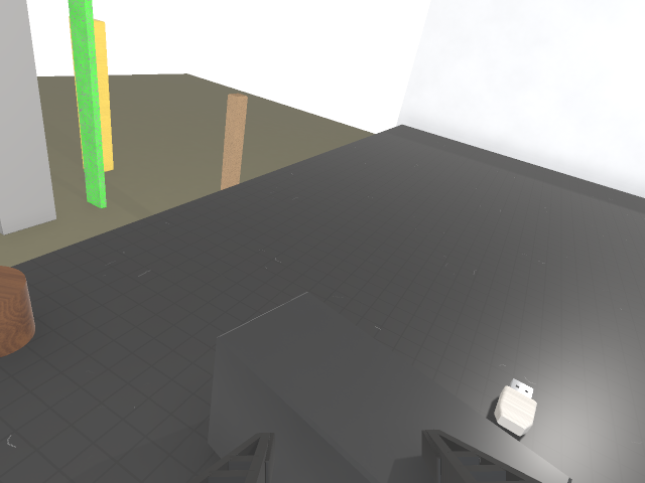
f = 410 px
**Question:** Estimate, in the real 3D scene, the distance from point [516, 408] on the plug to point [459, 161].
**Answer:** 54.4 centimeters

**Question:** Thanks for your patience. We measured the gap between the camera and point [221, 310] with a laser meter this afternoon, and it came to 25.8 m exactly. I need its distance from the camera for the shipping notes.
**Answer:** I think there's been a mix-up: it looks like 25.8 centimeters, not 25.8 m.

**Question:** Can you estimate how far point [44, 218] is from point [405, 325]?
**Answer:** 212.1 centimeters

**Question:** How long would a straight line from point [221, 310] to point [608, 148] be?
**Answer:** 76.8 centimeters

